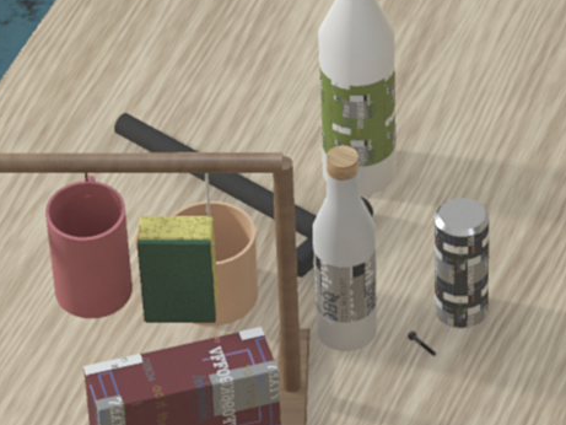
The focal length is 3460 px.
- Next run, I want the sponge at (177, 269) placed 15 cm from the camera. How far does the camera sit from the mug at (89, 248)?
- 313 cm
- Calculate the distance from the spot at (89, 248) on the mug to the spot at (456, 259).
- 40 cm
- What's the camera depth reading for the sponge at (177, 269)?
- 319 cm
